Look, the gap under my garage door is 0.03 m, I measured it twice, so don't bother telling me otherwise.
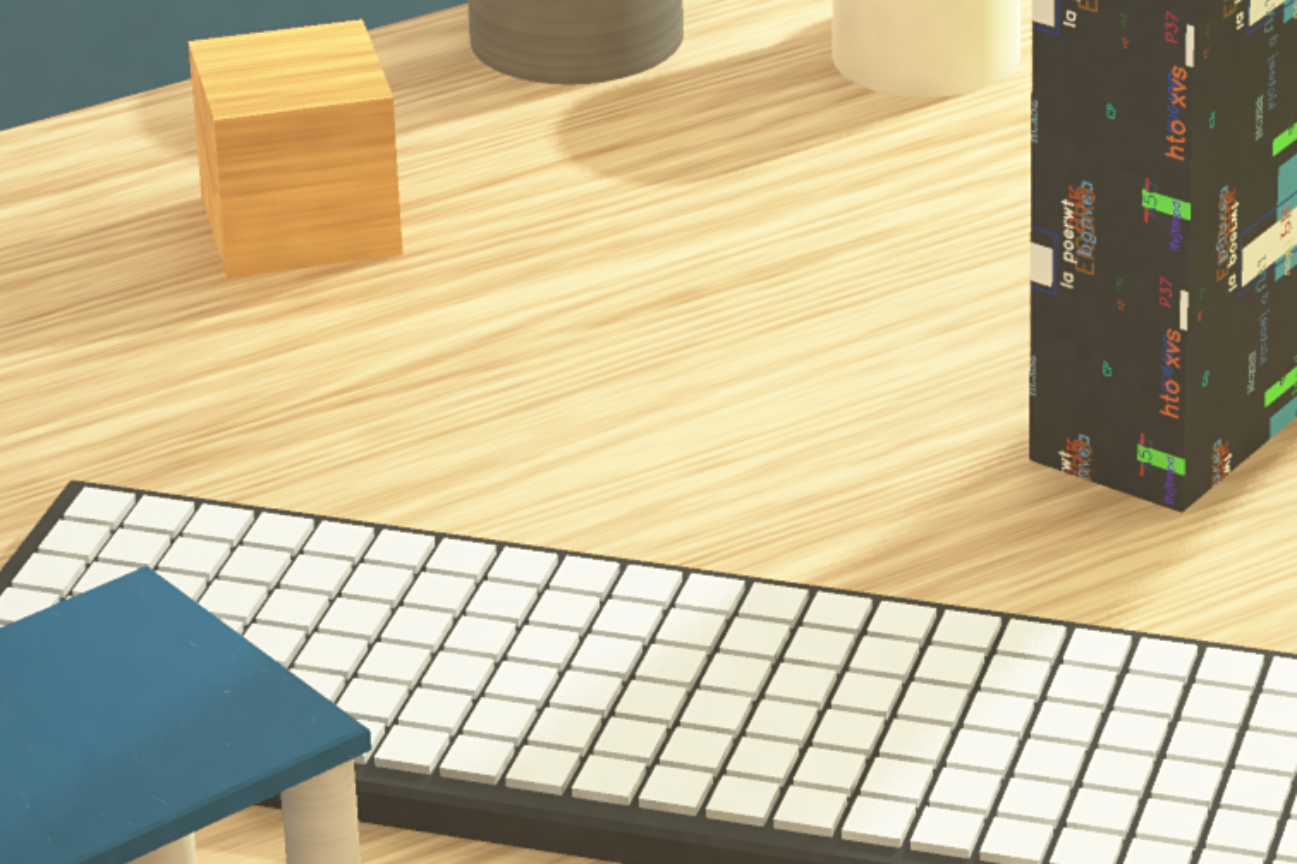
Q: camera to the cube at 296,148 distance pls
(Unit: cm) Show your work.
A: True span: about 6.3 cm
Edge pixels: (200, 160), (393, 136)
Span in the image = sqrt((393 - 200)^2 + (160 - 136)^2) = 194 px
Focal length: about 5080 px
Depth = focal length * true span / span in the image = 5080 * 6.3 / 194 = 165.0 cm
